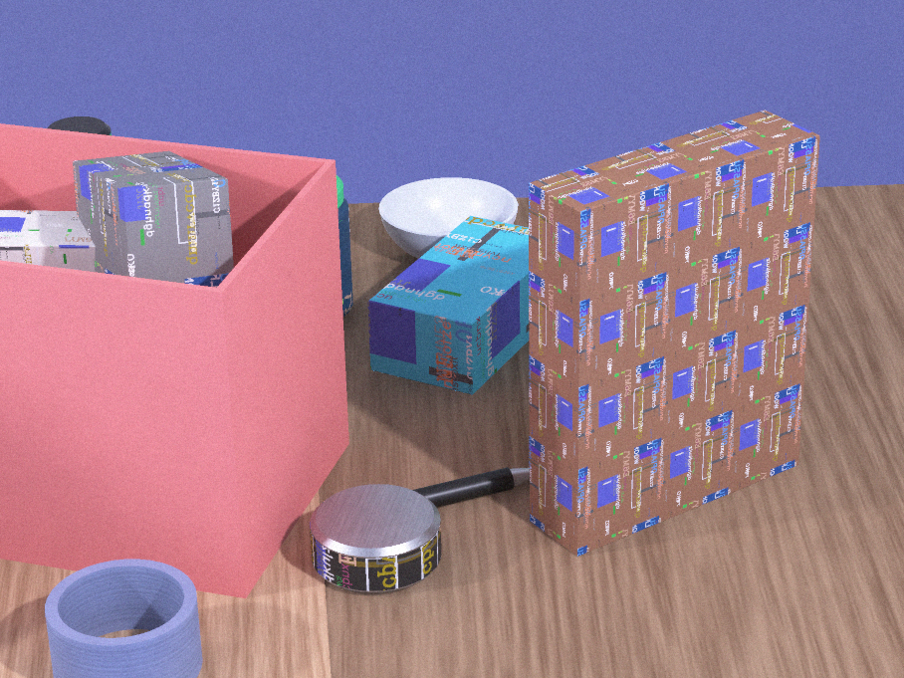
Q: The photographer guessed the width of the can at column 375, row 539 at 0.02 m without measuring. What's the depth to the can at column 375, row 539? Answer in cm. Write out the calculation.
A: True size ≈ 8.3 cm
Edges: (311, 540), (440, 537)
Size in the image = √((440 - 311)² + (540 - 537)²) = 129 px
Focal length ≈ 2280 px
Distance = focal length · true size / size in the image = 2280 · 8.3 / 129 = 146.7 cm
